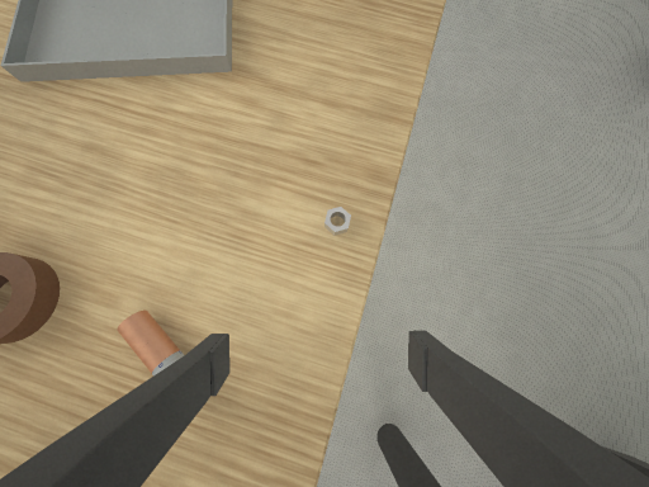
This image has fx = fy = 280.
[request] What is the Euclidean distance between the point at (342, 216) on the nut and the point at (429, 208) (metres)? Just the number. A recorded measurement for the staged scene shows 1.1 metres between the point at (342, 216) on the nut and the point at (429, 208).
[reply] 1.1
